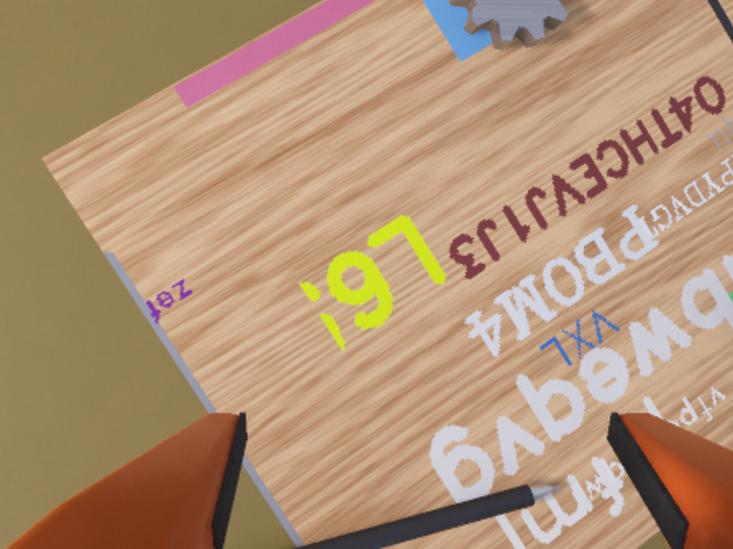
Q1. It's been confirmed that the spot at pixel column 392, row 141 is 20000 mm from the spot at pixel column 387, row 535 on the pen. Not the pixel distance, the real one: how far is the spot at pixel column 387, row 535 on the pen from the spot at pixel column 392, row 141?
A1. About 125 mm, going by the photo. Is 20000 mm a typo?

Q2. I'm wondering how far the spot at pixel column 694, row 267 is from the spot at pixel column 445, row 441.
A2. 108 mm

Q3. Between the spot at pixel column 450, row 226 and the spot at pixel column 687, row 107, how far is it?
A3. 98 mm

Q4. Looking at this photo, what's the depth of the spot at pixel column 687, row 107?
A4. 259 mm

